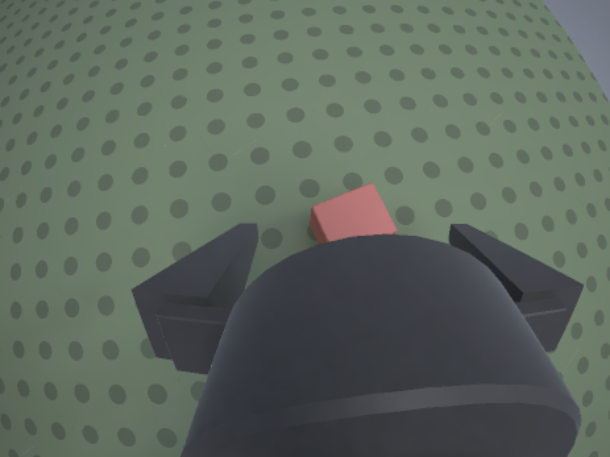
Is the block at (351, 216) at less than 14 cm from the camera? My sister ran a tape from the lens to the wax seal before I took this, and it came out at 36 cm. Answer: No
